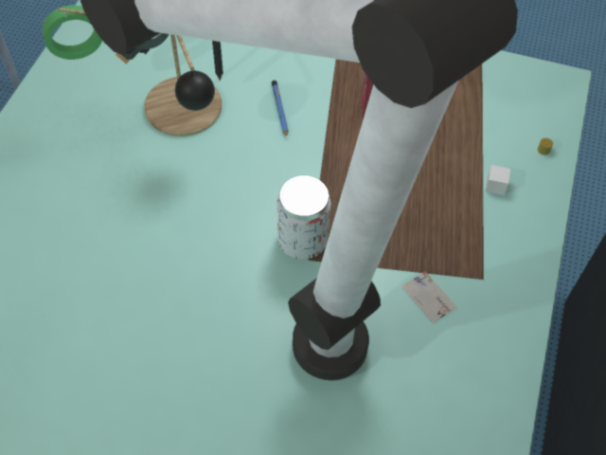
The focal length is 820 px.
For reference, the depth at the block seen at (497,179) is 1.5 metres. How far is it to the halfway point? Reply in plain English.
That comes to 0.75 metres.
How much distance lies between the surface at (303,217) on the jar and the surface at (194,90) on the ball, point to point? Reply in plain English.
I get 0.284 metres.
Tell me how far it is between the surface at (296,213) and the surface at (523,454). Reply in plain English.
I get 0.513 metres.
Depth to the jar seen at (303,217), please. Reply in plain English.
That's 1.33 metres.
